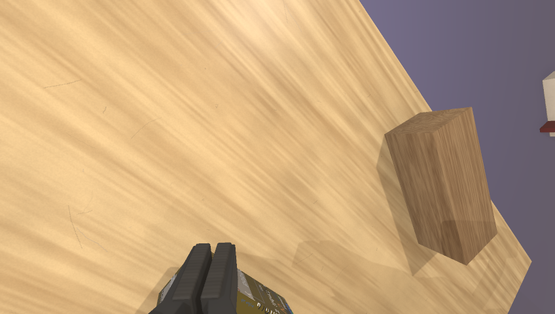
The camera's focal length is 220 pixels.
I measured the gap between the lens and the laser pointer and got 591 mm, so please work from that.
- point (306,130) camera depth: 162 mm
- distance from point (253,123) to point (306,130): 41 mm
